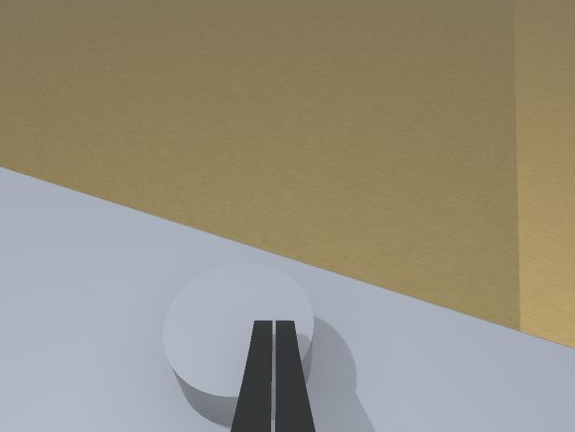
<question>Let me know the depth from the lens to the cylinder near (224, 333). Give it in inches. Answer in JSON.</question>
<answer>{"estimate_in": 5.8}</answer>
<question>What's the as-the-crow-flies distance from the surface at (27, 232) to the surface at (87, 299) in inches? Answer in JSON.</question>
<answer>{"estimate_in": 2.5}</answer>
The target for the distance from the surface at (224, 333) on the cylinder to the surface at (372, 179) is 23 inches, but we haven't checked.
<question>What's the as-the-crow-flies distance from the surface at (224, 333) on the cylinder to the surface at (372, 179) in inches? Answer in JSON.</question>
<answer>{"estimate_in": 48.1}</answer>
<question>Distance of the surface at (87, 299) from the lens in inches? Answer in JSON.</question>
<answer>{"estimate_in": 7.5}</answer>
